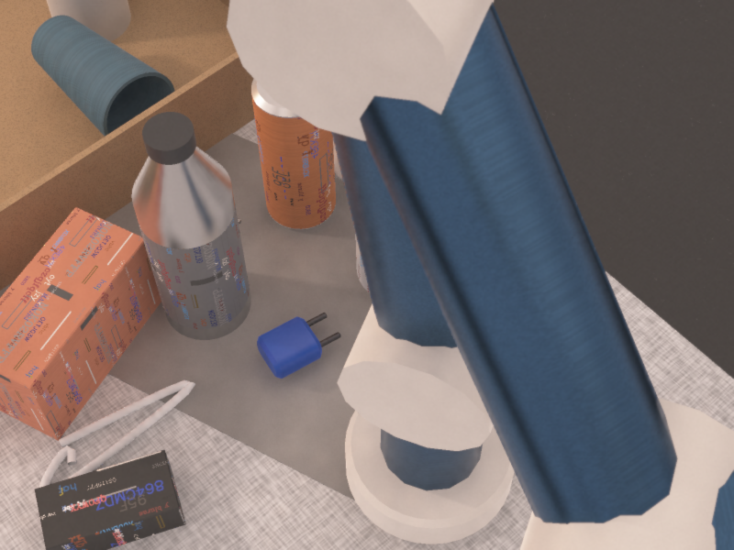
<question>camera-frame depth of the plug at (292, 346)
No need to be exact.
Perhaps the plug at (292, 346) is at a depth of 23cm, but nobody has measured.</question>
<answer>78cm</answer>
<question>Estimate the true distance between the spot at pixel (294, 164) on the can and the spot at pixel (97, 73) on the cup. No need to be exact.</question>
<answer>18cm</answer>
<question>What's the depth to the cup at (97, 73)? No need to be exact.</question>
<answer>85cm</answer>
